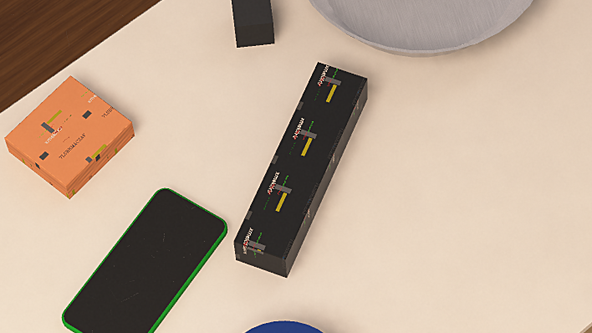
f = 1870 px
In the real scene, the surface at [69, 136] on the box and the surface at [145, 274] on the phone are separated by 0.15 metres, point to point.
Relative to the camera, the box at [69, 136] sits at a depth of 1.66 metres.
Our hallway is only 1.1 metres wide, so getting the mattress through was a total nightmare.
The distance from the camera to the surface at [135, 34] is 1.74 metres.
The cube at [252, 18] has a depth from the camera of 1.7 metres.
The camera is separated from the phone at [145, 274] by 1.61 metres.
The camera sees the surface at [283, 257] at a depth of 1.58 metres.
